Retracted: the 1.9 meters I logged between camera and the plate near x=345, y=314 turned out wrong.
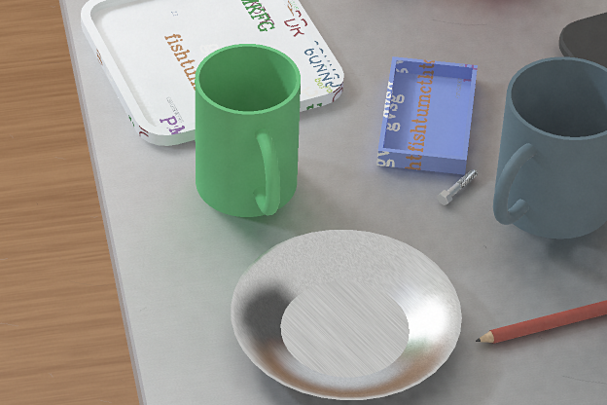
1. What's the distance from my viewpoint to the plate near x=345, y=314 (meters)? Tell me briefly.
Its depth is about 1.57 meters.
